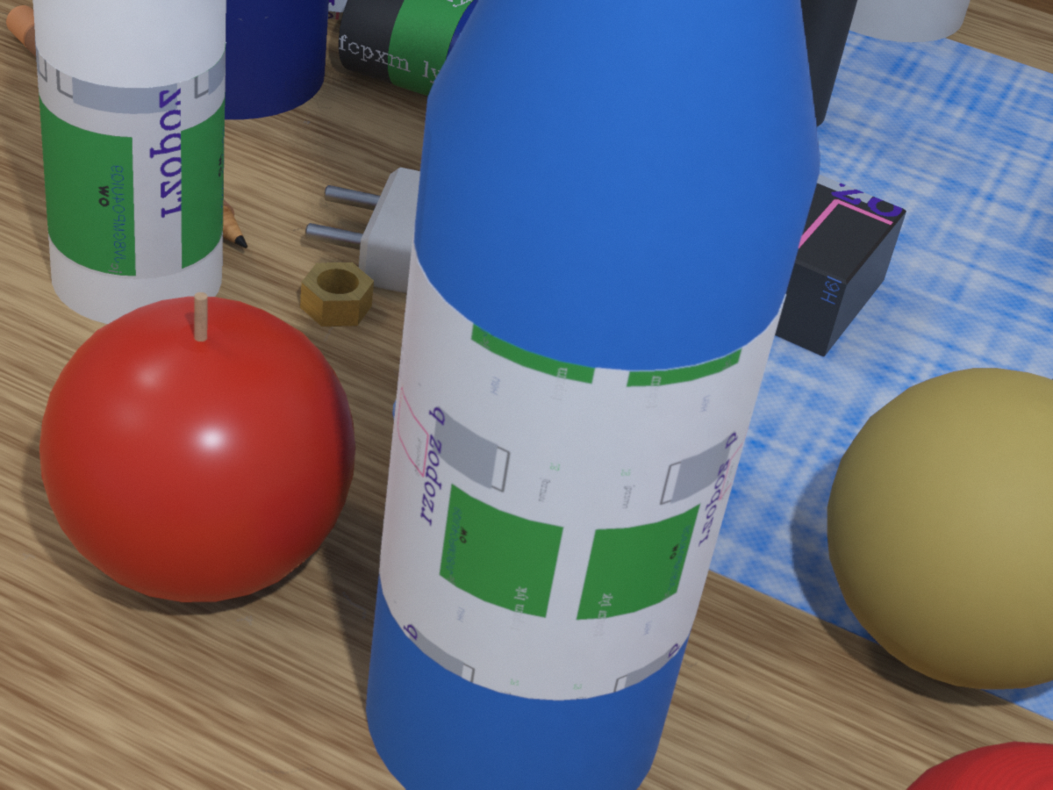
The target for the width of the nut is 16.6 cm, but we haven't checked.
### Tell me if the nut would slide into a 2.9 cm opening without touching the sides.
Yes.

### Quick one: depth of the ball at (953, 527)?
32.5 cm.

